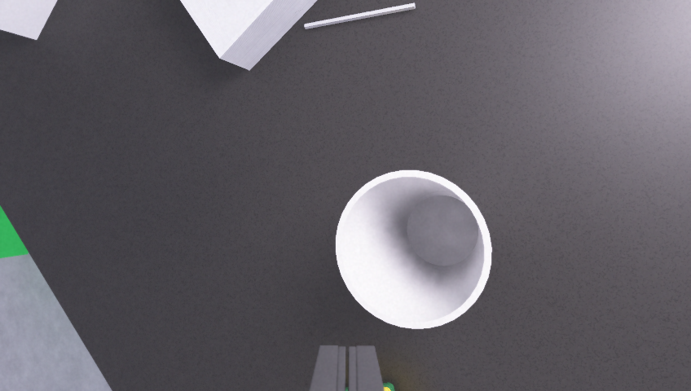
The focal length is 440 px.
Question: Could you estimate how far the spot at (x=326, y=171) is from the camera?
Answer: 12.6 inches, roughly.

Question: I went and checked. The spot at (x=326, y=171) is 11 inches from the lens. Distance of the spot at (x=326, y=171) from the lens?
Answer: That's given as 11 inches.

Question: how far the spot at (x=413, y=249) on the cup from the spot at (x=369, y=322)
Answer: 2.2 inches

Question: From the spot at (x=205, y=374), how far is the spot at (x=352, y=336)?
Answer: It comes to 4.9 inches.

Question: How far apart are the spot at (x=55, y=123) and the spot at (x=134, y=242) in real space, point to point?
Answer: 5.3 inches

